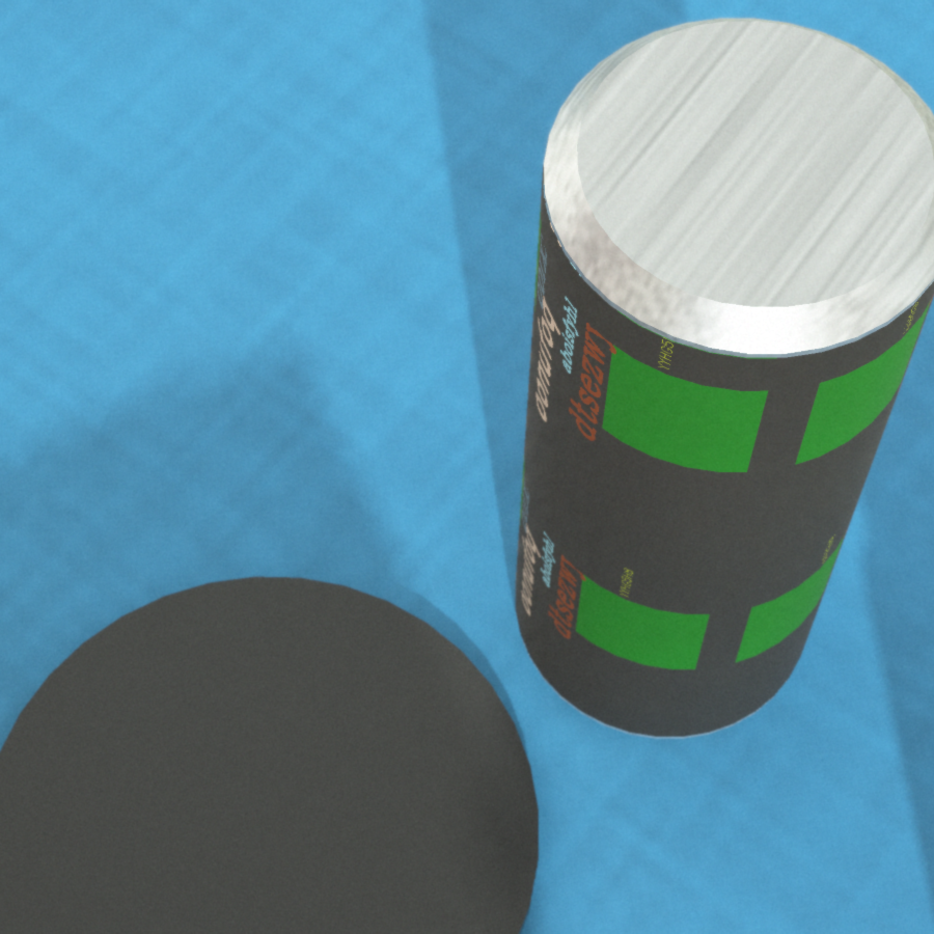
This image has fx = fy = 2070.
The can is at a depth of 252 millimeters.
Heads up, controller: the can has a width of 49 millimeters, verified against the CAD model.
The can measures 49 millimeters across.
